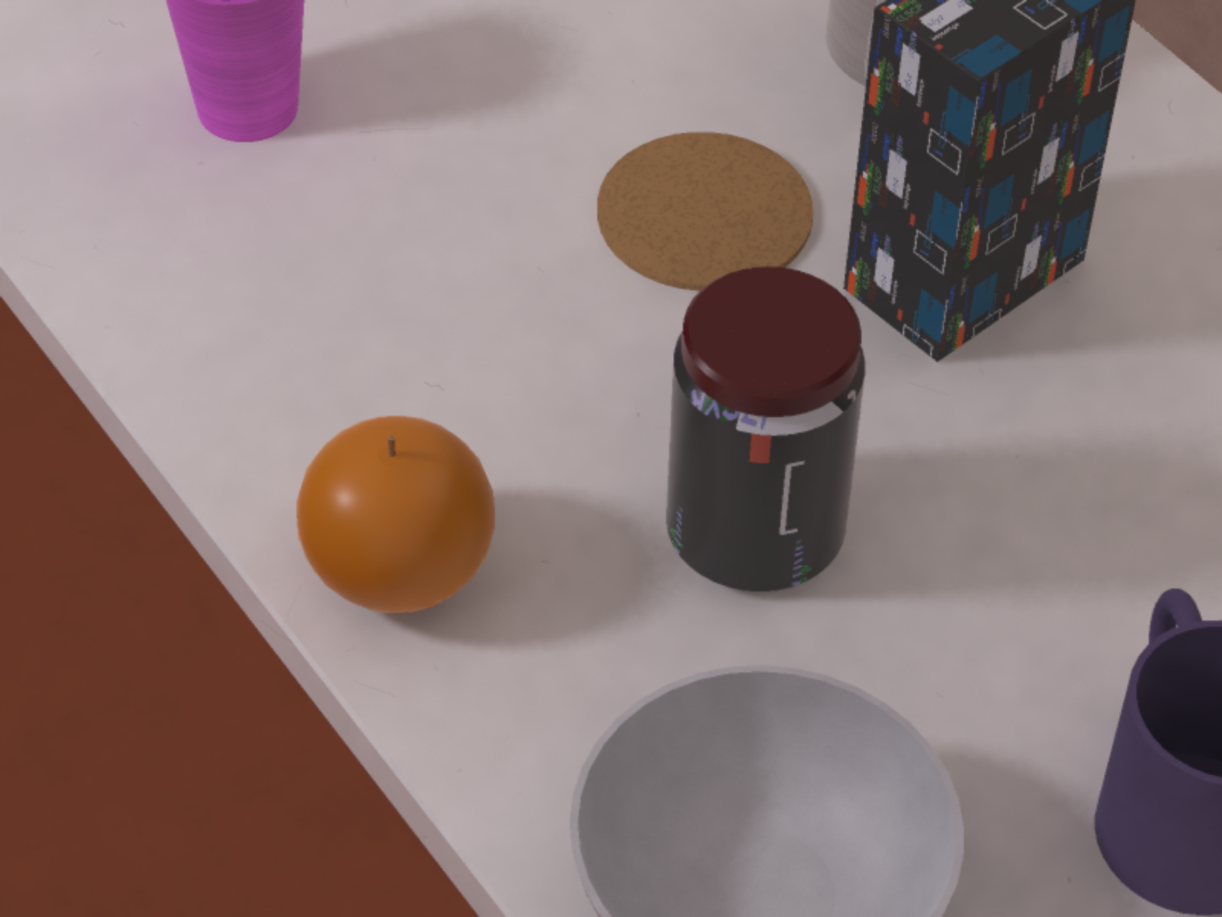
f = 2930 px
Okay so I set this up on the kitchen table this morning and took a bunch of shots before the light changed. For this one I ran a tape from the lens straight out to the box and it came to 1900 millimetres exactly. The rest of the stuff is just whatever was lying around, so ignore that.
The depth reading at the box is 1900 millimetres.
